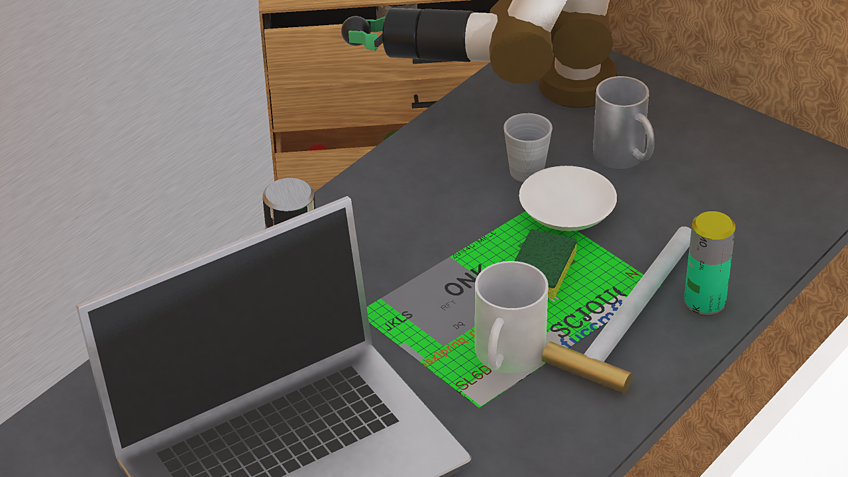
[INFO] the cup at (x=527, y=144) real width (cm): 6
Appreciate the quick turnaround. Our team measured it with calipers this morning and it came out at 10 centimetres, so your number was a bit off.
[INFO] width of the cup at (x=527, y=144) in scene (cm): 10
